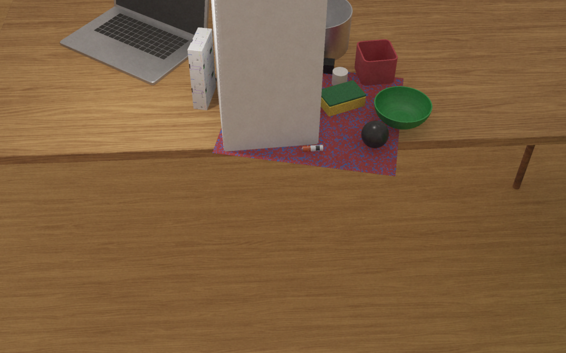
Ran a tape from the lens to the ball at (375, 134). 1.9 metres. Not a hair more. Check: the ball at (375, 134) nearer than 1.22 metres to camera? nope
